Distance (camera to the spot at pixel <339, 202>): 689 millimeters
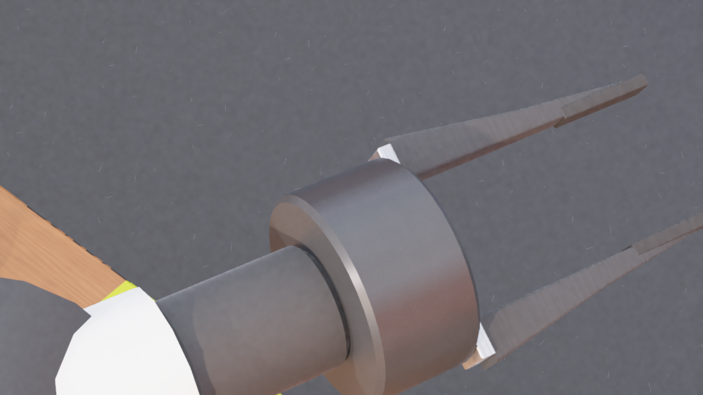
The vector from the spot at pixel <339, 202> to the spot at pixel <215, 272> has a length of 1567 millimeters.
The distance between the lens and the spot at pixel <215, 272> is 2241 millimeters.
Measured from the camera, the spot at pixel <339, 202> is 689 millimeters away.
